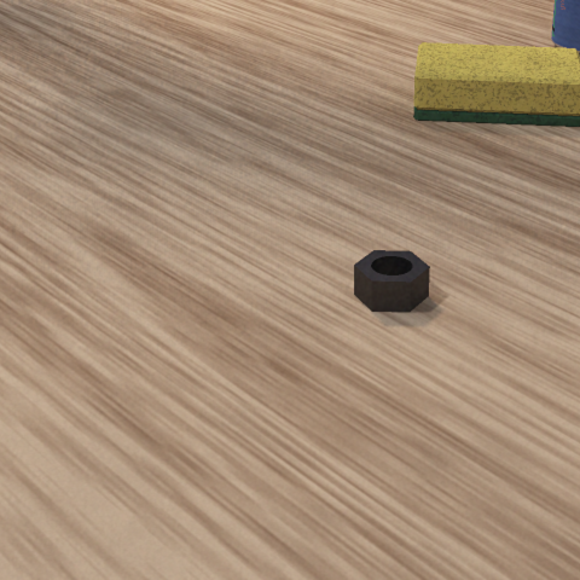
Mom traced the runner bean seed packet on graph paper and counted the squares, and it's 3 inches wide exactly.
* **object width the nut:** 1 inch.
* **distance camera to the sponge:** 24 inches.
